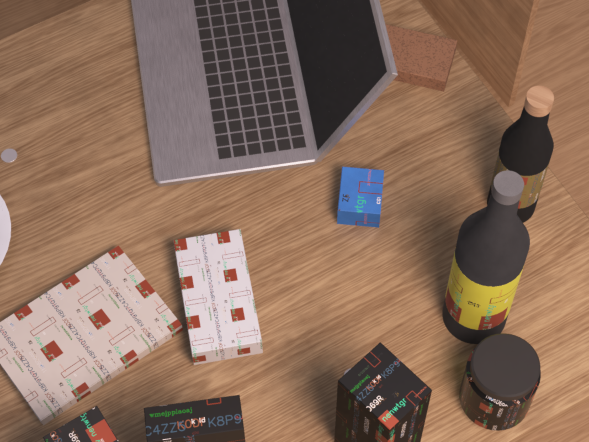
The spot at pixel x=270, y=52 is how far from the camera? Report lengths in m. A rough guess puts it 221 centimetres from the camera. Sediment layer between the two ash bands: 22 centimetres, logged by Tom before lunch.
1.73
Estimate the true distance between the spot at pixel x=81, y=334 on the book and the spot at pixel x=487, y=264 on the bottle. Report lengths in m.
0.48
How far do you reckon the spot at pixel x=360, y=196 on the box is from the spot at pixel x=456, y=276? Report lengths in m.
0.21
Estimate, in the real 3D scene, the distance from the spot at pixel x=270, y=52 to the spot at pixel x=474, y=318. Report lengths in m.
0.48
